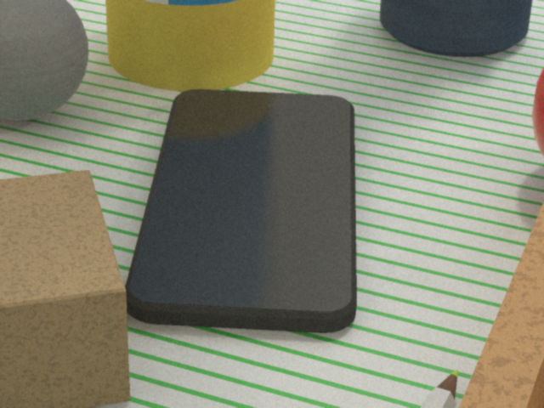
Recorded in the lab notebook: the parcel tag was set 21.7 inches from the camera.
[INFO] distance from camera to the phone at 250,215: 17.5 inches.
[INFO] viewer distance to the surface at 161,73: 21.3 inches.
